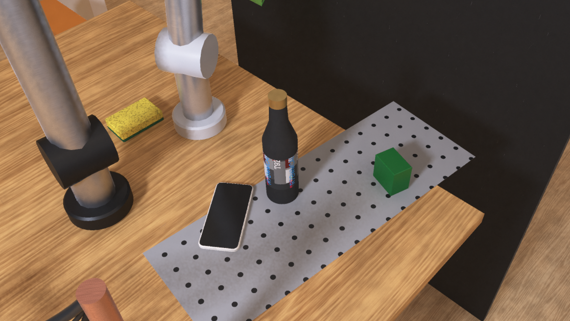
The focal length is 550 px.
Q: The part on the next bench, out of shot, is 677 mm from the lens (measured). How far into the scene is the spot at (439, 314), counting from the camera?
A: 1818 mm
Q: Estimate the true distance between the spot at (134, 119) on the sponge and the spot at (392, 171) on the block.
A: 536 mm
